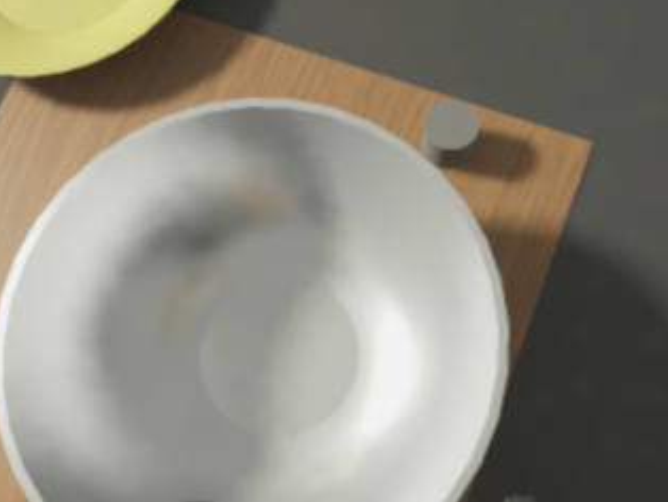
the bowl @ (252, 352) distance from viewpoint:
0.2 m
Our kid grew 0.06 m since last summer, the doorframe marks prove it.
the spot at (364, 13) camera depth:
0.25 m
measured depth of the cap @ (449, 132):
0.2 m
